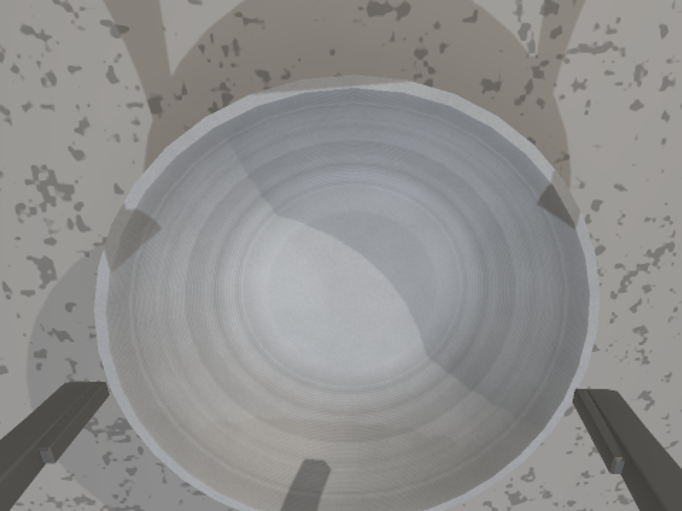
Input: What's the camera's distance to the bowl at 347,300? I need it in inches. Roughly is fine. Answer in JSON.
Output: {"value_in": 7}
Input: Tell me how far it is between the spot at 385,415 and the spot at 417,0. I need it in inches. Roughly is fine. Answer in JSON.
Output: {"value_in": 6}
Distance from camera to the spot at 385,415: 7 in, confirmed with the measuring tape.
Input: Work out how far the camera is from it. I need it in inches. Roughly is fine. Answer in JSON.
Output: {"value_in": 7}
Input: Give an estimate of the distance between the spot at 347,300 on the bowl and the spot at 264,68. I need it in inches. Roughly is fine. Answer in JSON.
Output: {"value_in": 3}
